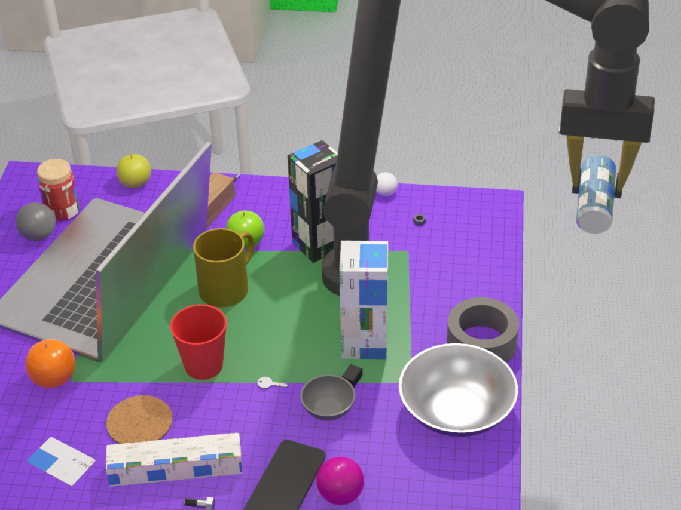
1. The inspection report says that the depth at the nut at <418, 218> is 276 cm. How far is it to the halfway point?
It works out to 138 cm.
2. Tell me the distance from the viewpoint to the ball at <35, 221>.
The camera is 268 cm from the ball at <35, 221>.
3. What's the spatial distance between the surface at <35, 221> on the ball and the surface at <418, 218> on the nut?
I get 79 cm.
